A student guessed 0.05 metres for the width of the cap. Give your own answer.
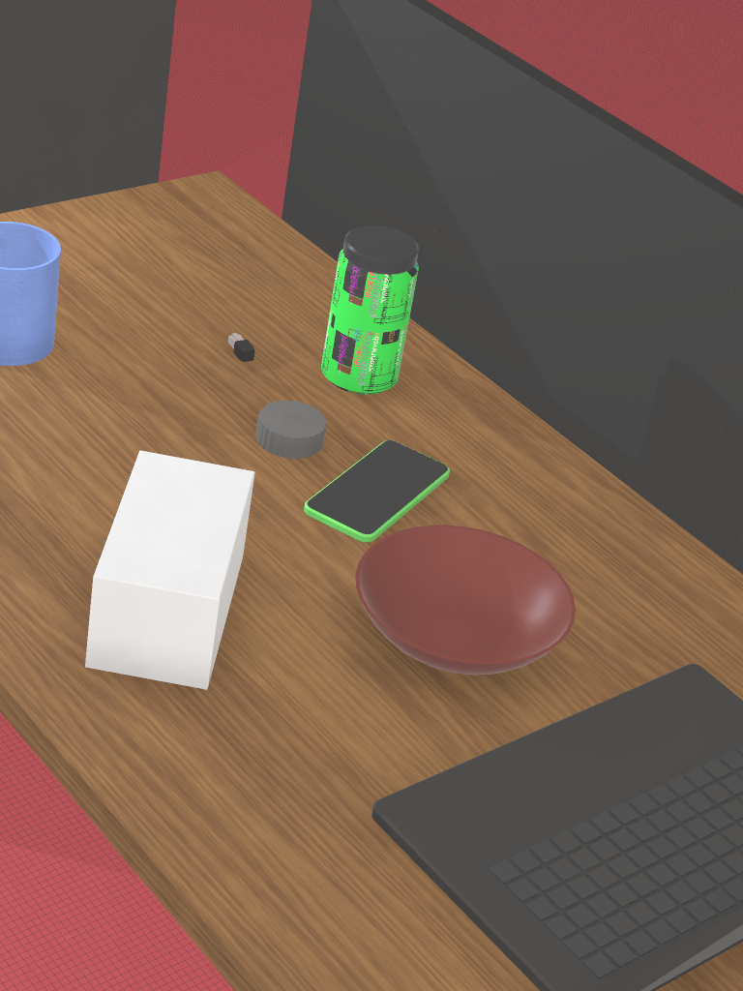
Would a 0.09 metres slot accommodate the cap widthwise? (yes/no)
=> yes
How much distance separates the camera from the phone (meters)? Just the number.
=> 1.72
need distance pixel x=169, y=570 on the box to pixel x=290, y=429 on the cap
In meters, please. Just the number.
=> 0.32
